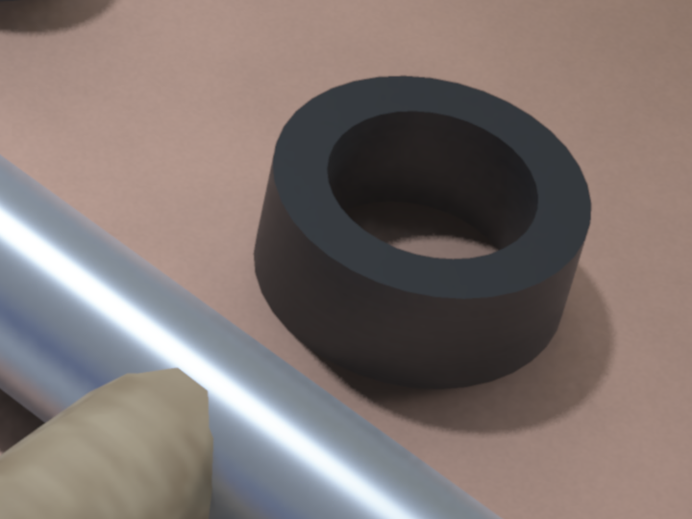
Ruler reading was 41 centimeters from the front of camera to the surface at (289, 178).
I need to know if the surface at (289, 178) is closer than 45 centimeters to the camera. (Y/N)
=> Y.
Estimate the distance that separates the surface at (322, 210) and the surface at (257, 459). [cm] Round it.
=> 5 centimeters.
